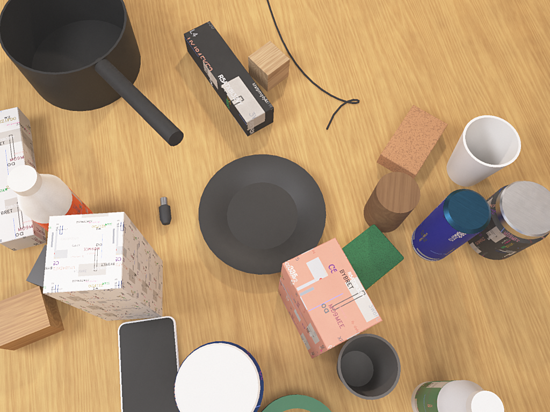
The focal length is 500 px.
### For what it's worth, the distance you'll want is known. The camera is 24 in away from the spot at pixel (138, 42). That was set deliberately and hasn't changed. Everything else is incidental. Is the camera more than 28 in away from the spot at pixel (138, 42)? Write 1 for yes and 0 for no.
0

